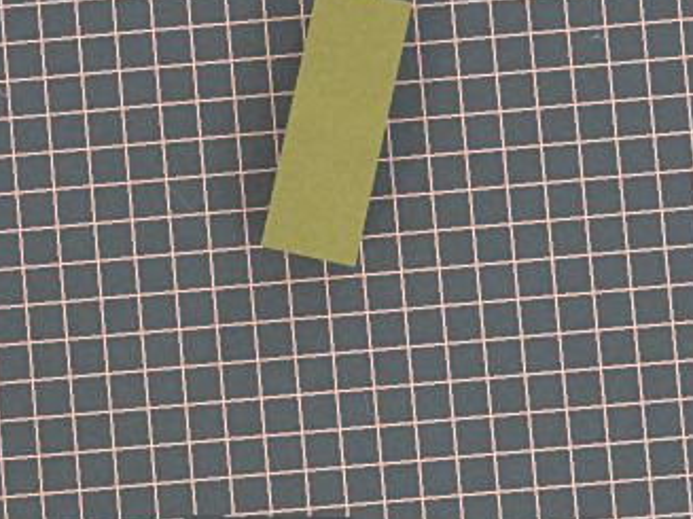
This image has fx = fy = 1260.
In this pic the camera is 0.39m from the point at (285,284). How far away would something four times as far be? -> 1.56m
